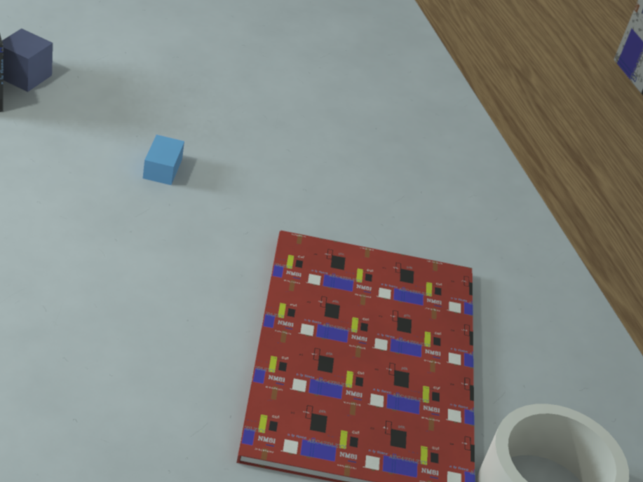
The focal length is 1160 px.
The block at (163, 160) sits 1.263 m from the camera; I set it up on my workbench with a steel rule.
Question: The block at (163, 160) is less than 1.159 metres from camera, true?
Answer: nope

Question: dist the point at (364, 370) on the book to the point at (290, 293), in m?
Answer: 0.117 metres

